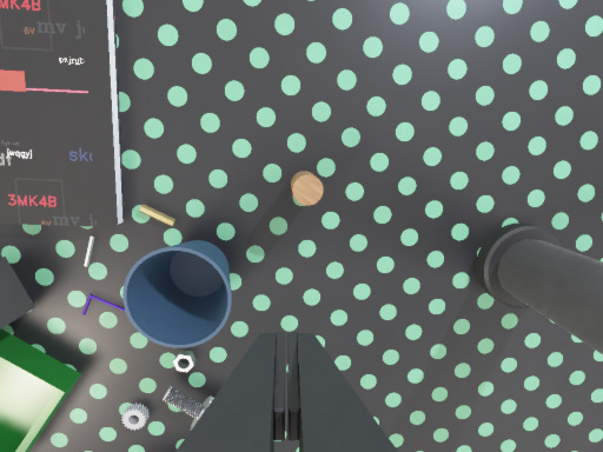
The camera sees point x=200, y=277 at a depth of 0.4 m.
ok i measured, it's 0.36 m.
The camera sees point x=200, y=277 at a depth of 0.36 m.
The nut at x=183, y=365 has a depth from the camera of 0.38 m.
